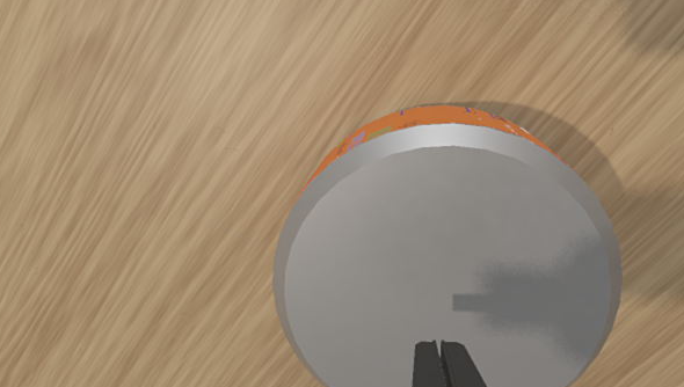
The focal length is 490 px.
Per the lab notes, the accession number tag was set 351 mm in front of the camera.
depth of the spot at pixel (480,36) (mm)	130
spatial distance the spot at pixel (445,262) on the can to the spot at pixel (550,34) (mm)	67
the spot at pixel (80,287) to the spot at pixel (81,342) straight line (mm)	22
